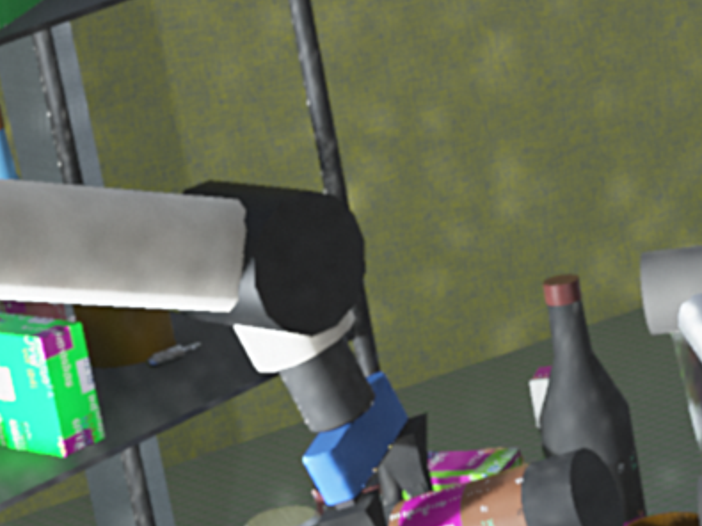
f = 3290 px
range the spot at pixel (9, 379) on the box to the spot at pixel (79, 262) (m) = 0.29
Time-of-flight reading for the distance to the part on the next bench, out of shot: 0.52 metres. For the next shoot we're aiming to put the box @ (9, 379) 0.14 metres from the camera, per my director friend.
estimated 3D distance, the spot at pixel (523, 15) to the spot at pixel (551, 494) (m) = 3.73
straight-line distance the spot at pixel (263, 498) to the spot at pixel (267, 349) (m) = 3.23
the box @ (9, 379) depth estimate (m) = 2.41
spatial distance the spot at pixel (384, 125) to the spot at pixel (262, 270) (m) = 3.63
